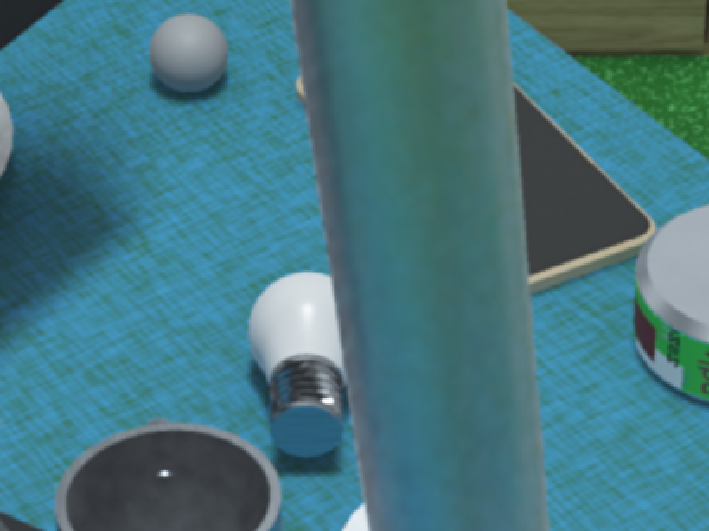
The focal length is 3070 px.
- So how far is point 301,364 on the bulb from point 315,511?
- 51mm.
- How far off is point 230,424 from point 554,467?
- 115mm.
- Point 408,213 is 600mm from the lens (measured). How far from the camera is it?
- 600mm.
